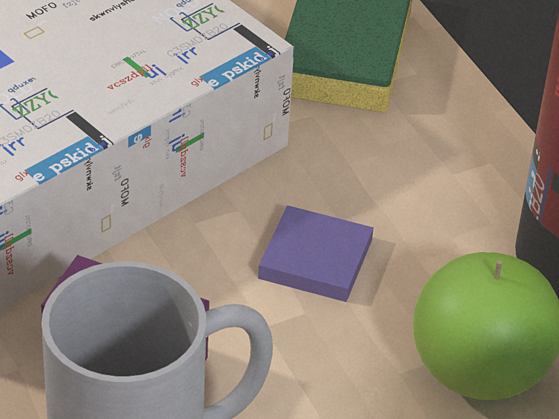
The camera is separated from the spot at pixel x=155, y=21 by 0.99 meters.
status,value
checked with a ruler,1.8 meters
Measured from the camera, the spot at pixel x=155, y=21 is 1.8 meters away.
